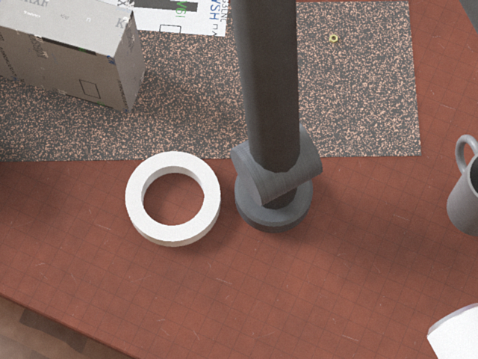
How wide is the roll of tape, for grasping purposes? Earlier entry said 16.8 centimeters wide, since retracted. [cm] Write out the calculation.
Depth: about 111.1 cm
Edges: (126, 204), (220, 193)
Size in pixels = sqrt((220 - 126)^2 + (204 - 193)^2) = 95 px
Focal length: about 930 px
True size = depth * size in pixels / focal length = 111.1 * 95 / 930 = 11.3 cm
